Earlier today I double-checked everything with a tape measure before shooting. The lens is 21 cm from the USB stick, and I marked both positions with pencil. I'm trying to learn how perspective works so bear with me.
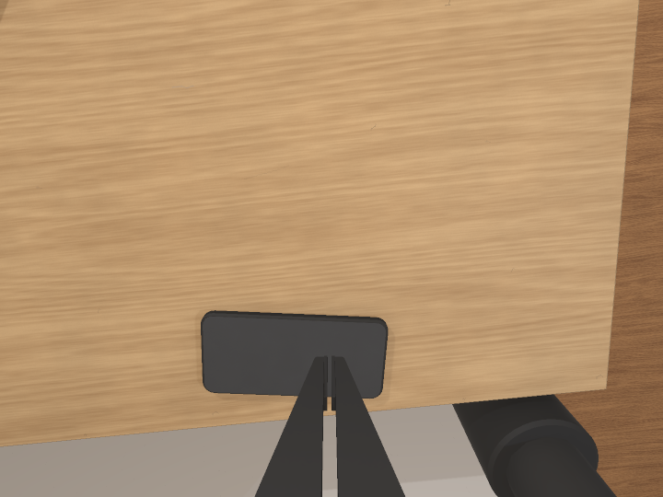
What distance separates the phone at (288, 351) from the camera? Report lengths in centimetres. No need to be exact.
32
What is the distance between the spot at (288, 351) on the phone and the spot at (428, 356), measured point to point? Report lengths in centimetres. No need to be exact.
11
